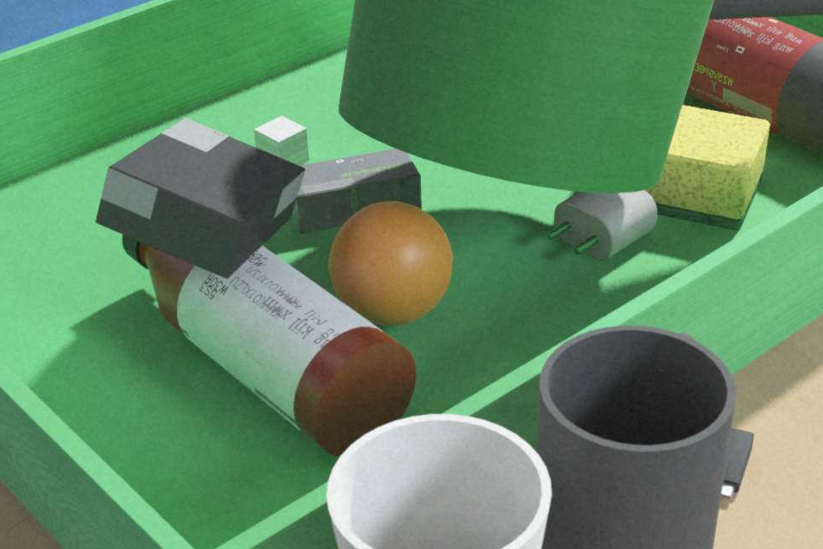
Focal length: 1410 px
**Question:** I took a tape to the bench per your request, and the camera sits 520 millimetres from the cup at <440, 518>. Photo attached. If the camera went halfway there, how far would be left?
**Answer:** It works out to 260 millimetres.

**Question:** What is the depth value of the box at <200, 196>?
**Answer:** It's 625 millimetres away.

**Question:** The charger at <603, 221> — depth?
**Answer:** That's 730 millimetres.

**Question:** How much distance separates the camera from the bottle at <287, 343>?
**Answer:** The depth is 612 millimetres.

